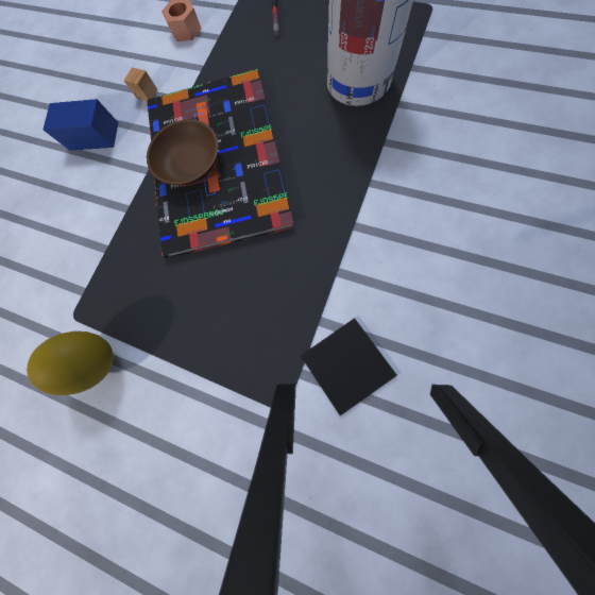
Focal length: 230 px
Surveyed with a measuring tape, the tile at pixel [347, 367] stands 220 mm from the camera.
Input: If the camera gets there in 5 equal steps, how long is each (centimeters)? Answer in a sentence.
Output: Going by the figure you gave, it's 4.4 cm.
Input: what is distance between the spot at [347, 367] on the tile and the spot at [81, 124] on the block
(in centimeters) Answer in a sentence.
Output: I get 40.6 cm.
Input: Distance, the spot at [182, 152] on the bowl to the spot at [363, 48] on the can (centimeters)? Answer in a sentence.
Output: It comes to 21.4 cm.
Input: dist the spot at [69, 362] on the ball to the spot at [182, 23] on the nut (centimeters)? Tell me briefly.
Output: 43.3 cm
